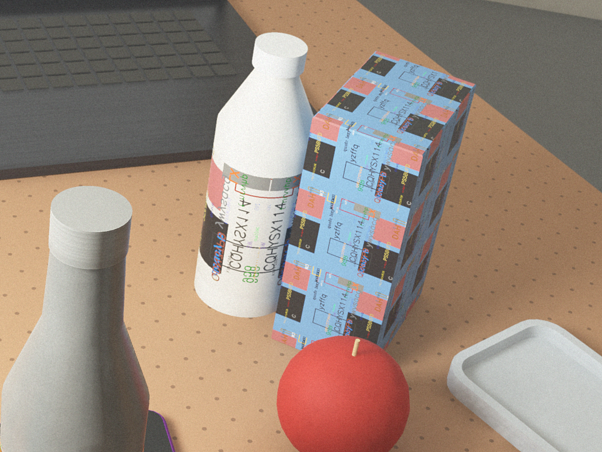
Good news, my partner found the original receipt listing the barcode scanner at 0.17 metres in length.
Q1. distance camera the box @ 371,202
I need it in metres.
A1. 0.733 metres

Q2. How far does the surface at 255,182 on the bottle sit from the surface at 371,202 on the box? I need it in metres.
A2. 0.075 metres

